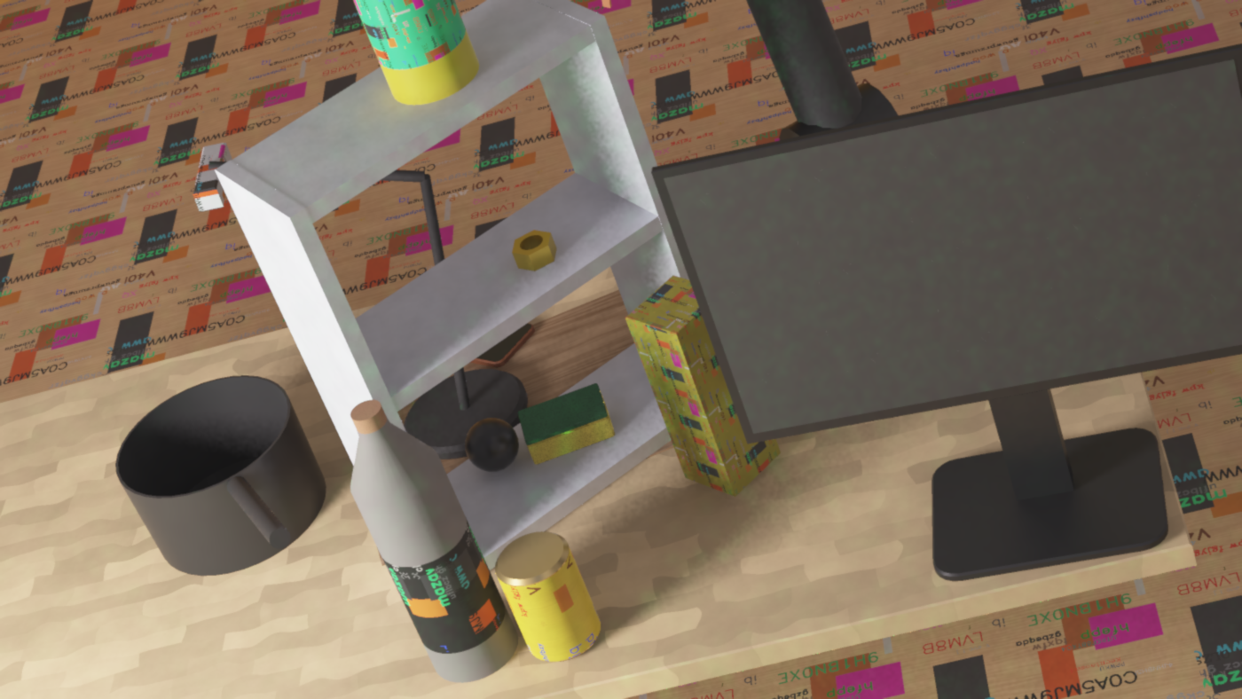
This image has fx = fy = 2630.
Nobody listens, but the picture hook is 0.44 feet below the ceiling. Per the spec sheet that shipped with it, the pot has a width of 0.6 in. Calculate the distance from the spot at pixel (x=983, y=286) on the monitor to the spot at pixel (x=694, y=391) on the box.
1.2 feet.
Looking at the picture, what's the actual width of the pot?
That 0.6 in doesn't fit this picture. I'd estimate 0.6 feet.
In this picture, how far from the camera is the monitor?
7.7 feet.
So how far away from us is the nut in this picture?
8.6 feet.
